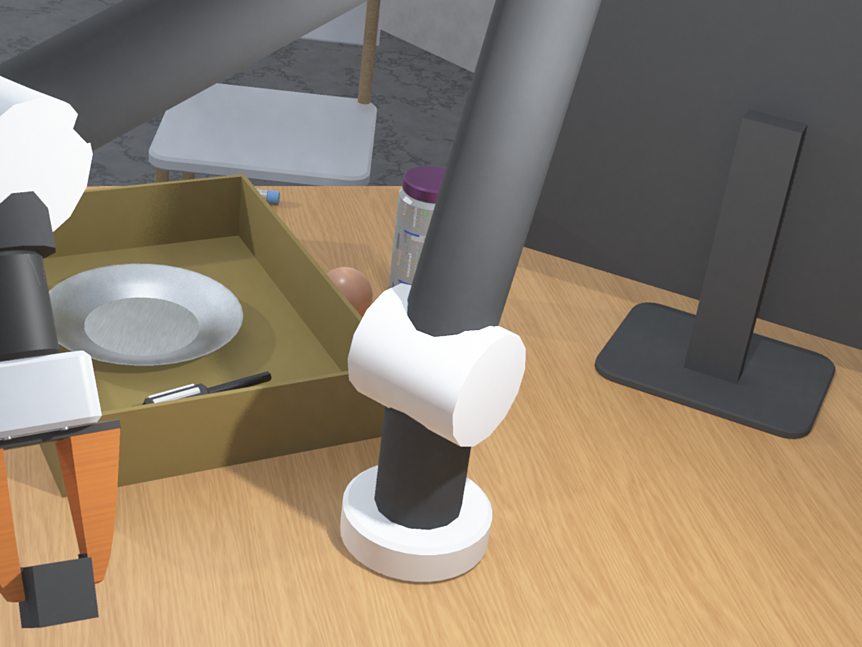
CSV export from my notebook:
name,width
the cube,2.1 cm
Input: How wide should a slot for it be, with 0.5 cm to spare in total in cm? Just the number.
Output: 2.6
